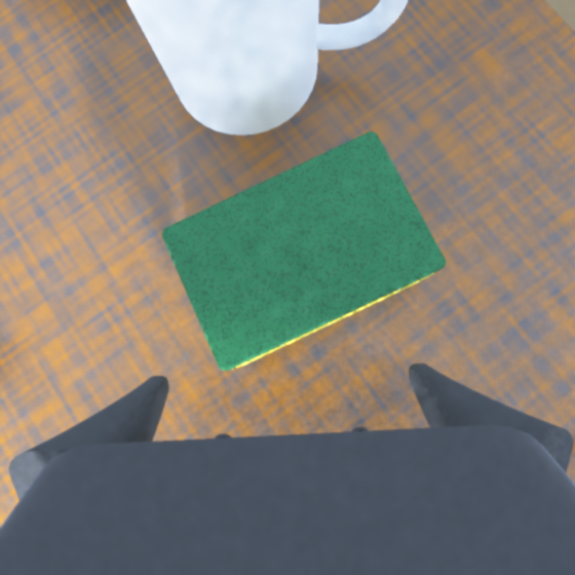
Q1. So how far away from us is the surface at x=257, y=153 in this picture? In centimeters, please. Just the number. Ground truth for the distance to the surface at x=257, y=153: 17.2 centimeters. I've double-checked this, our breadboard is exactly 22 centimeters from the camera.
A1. 17.2

